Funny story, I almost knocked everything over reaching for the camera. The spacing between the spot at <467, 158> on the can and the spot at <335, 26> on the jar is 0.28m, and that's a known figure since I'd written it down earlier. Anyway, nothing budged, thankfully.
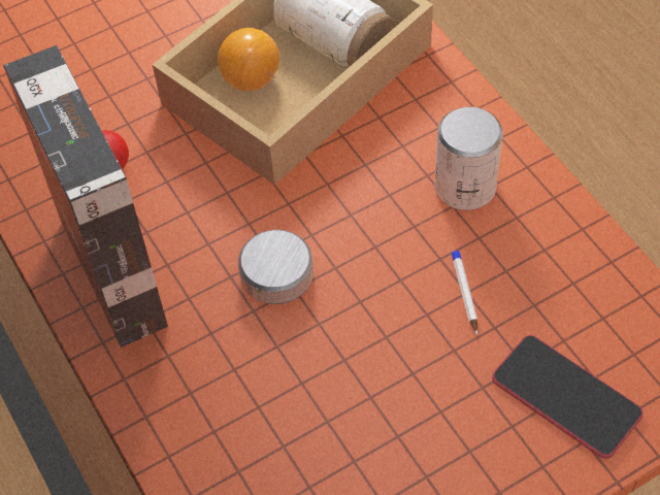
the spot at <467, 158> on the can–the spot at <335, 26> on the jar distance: 0.28m
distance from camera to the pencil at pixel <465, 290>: 1.45m
